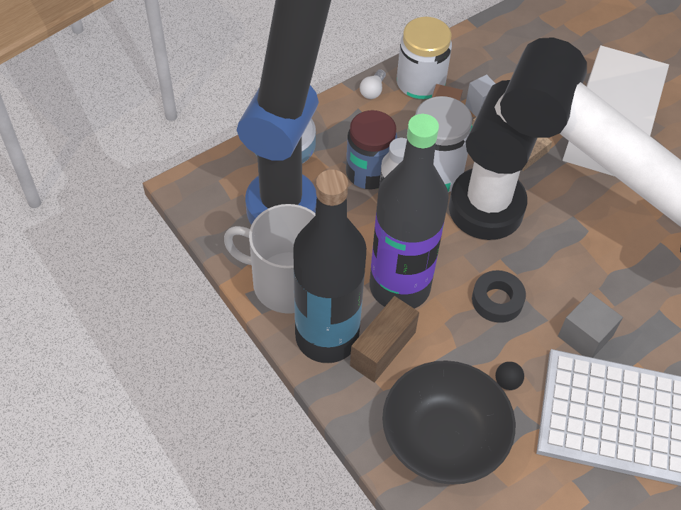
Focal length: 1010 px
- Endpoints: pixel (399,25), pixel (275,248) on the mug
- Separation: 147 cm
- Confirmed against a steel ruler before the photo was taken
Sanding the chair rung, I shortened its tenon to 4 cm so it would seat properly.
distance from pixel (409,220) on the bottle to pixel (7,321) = 128 cm
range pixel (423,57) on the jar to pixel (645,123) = 30 cm
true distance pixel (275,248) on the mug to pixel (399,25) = 147 cm
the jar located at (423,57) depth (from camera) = 134 cm
